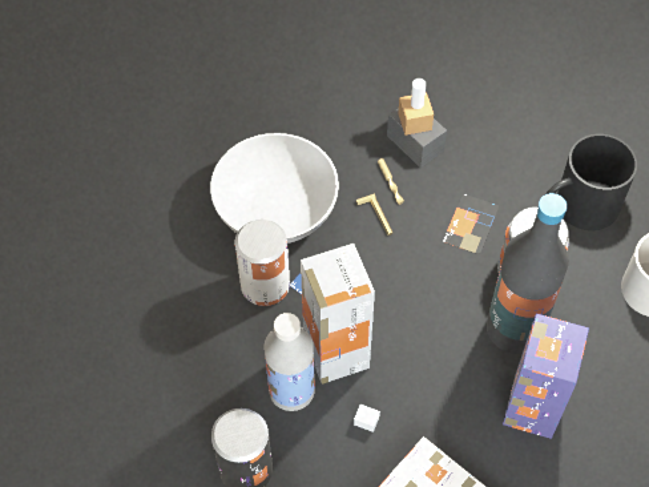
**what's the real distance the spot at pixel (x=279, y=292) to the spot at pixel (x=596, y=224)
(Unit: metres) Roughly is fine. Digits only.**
0.4

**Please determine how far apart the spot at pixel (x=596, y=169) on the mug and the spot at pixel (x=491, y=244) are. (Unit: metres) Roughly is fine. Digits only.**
0.2

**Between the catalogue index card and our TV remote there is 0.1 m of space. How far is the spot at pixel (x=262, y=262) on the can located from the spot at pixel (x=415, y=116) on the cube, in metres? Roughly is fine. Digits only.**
0.3

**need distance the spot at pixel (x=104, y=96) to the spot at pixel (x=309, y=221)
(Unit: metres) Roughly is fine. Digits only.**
0.4

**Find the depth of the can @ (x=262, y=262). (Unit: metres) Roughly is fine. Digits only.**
1.4

